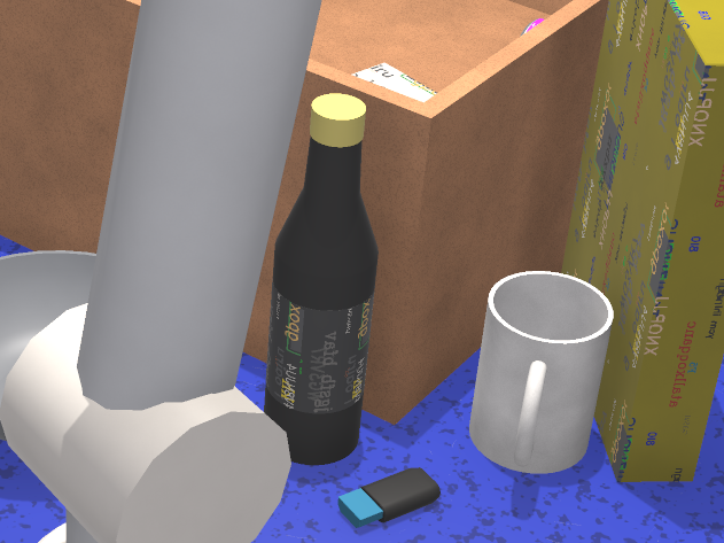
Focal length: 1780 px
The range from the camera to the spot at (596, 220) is 114cm.
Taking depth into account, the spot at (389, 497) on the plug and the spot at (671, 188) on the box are 24.2cm apart.
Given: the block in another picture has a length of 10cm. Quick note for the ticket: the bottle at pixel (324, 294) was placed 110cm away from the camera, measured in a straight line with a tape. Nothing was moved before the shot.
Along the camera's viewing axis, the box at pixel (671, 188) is 107.5cm out.
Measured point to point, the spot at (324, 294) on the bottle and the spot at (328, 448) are 12.4cm apart.
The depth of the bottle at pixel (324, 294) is 110cm.
